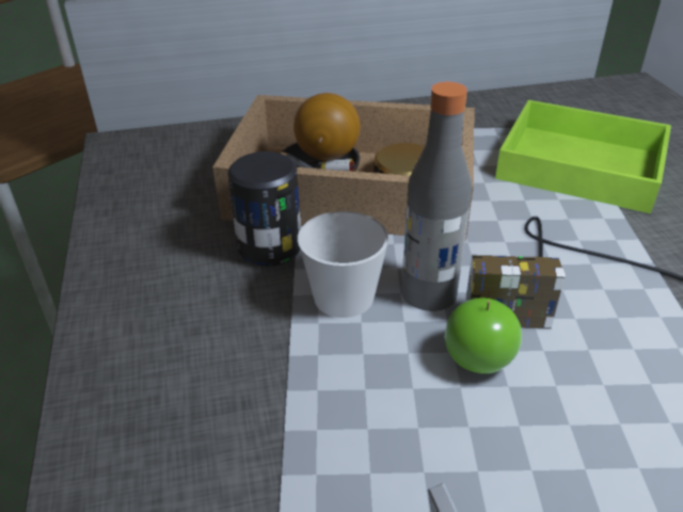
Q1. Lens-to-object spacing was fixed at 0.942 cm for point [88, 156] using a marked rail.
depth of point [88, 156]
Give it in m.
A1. I think there's been a mix-up: it looks like 0.942 m, not 0.942 cm.

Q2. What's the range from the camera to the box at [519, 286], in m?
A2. 0.623 m

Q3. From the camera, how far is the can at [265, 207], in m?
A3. 0.684 m

